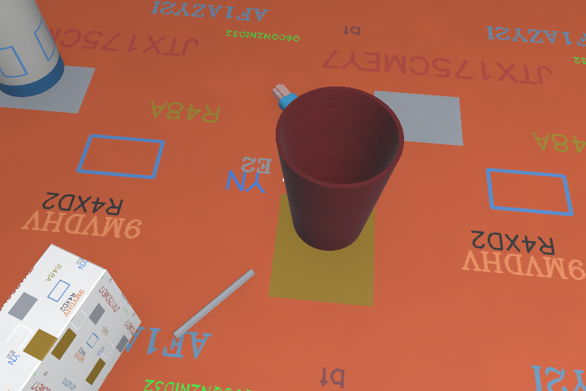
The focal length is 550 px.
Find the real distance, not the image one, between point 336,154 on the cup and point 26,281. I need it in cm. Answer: roughly 22.2 cm
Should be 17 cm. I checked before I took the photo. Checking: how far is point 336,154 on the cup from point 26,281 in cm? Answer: 17 cm
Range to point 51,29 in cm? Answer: roughly 41.2 cm
